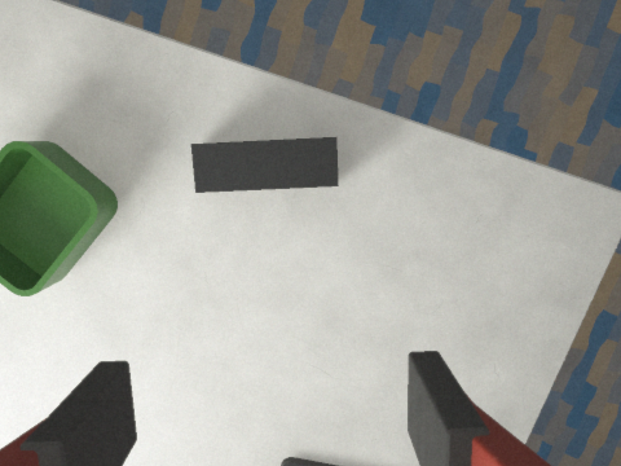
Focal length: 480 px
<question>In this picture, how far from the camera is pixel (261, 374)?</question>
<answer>Approximately 47.3 cm</answer>
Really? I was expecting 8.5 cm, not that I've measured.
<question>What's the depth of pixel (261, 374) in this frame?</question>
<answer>Approximately 47.3 cm</answer>
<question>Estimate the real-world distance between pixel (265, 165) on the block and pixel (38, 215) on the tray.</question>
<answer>Approximately 22.2 cm</answer>
